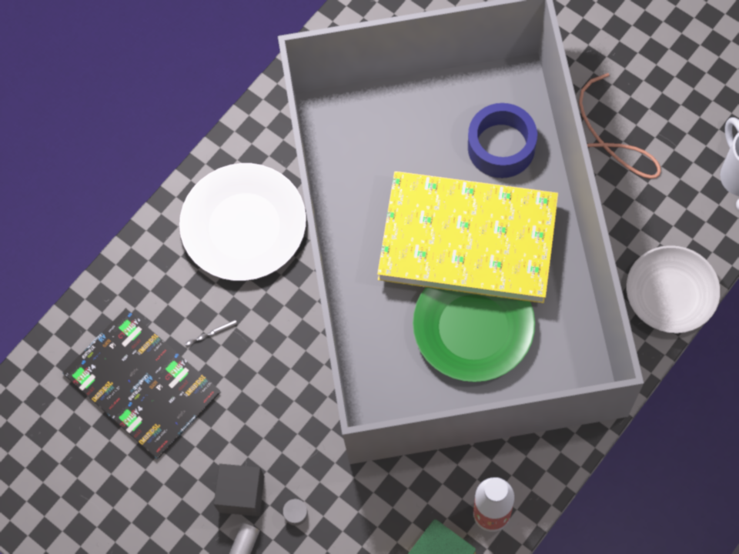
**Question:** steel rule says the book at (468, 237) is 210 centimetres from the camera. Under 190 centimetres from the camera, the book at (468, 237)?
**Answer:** no

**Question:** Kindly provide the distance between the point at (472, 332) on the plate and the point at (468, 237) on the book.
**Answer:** roughly 14 centimetres

